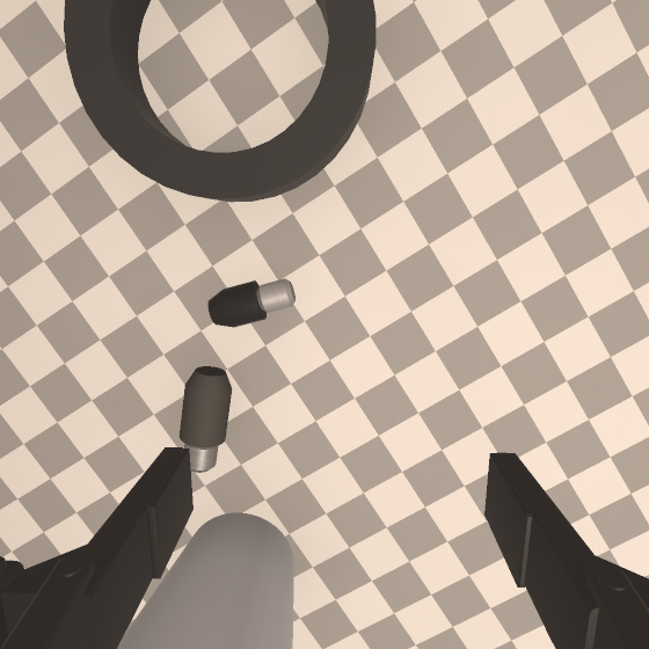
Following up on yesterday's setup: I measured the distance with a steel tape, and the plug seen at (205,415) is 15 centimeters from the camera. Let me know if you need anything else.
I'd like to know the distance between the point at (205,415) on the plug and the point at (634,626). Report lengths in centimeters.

~11.6 cm

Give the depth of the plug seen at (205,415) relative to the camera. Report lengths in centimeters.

15 cm

